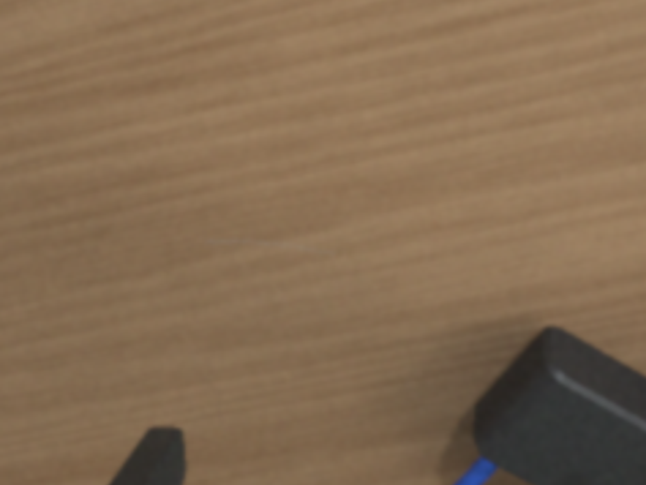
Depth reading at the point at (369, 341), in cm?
Depth: 21.8 cm.

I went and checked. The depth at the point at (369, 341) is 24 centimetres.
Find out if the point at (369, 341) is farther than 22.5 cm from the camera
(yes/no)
Yes.

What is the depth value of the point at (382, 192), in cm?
The camera is 21.8 cm from the point at (382, 192).

